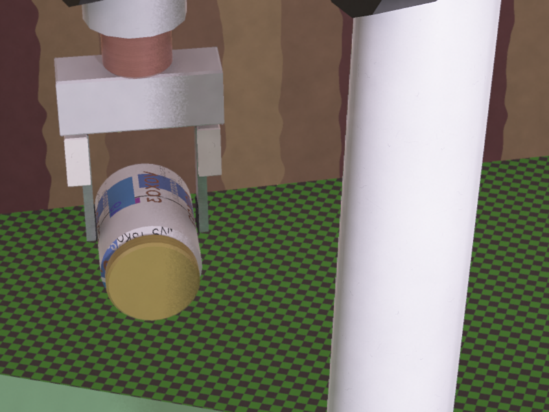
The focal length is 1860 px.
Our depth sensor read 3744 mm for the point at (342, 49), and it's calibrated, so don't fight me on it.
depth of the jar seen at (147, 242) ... 1510 mm
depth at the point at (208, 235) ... 3684 mm
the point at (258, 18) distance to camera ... 3672 mm
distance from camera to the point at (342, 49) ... 3744 mm
